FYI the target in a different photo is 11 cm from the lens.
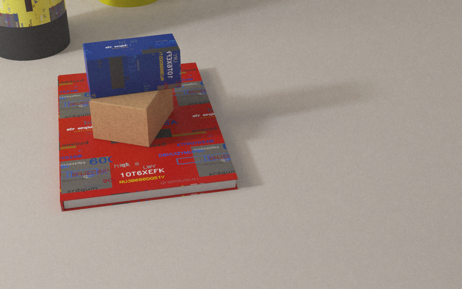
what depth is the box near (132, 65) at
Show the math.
Real span ≈ 4.9 cm
Opposite edges: (130, 38), (137, 92)
Span in pixels = √((137 − 130)² + (92 − 38)²) = 54 px
Focal length ≈ 710 px
Depth = focal length × real span / span in pixels = 710 × 4.9 / 54 = 64.4 cm
